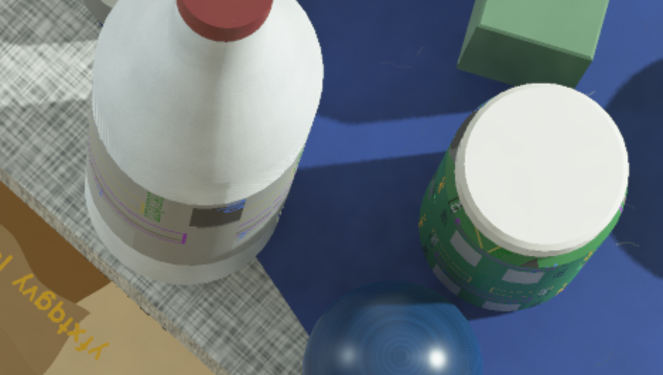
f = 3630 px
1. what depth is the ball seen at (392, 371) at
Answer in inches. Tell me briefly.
The distance from the camera to the ball seen at (392, 371) is 51.4 in.
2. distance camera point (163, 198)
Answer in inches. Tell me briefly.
The camera is separated from point (163, 198) by 48.3 in.
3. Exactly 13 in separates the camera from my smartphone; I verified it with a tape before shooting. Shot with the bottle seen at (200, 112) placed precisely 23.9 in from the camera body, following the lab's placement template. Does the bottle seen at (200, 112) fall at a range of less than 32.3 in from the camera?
yep
